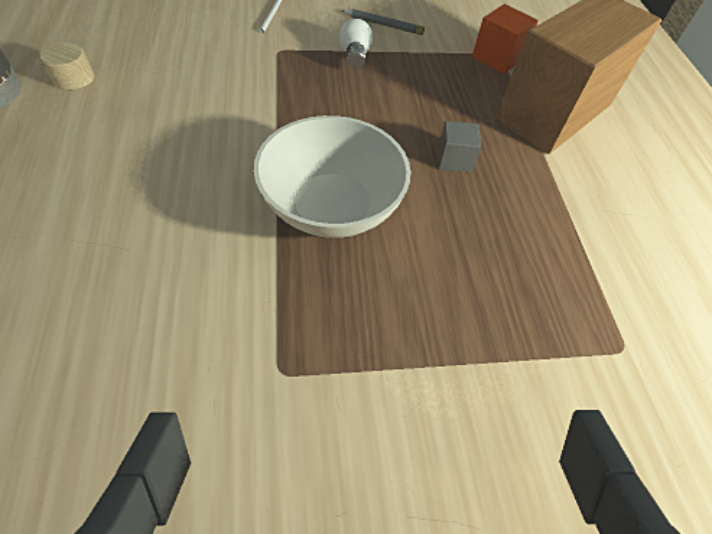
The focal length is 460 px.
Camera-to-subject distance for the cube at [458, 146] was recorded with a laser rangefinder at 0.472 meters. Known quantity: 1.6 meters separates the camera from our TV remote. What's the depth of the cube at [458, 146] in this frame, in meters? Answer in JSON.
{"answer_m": 0.472}
